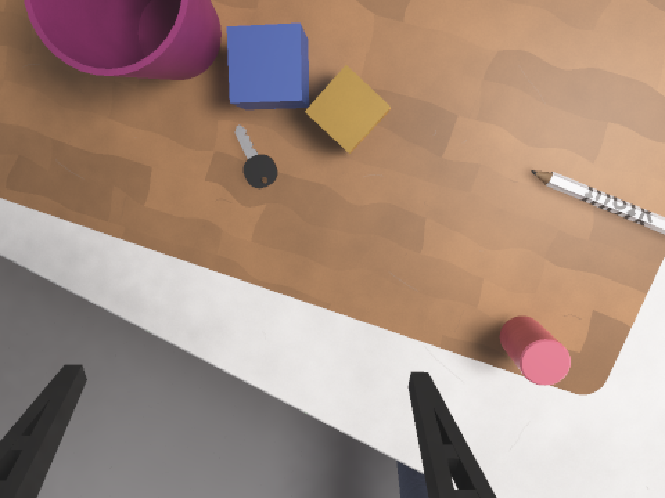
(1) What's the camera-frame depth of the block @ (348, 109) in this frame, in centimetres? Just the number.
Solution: 28.3
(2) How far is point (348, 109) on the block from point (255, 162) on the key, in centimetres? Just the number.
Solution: 7
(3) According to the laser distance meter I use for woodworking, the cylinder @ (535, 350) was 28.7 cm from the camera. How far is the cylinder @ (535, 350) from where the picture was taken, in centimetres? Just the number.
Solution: 28.7
